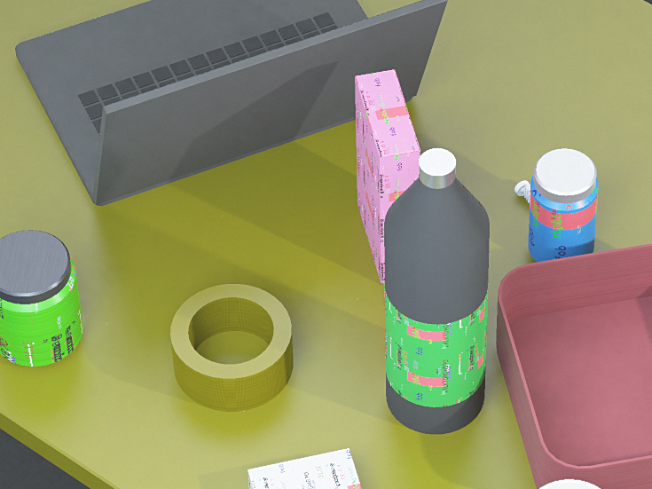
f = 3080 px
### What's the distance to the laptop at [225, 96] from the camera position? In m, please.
2.77 m

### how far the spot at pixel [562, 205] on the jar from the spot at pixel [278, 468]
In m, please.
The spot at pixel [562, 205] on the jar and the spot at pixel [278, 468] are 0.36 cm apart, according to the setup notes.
It looks closer to 0.36 m, so I'd double-check that 0.36 cm.

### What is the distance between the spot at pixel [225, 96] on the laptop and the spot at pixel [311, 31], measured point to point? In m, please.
0.27 m

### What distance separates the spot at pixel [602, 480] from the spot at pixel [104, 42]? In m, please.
0.72 m

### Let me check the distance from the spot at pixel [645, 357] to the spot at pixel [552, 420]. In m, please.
0.11 m

